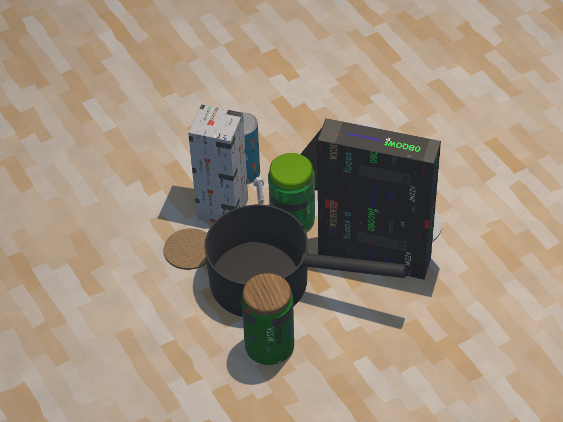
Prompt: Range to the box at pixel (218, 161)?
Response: about 2.46 m

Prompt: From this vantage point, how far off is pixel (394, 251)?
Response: about 2.46 m

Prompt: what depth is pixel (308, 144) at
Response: about 2.69 m

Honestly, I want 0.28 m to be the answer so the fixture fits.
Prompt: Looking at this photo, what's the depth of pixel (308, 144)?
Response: about 2.69 m

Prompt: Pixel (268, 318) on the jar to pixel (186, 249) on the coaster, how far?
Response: about 0.31 m

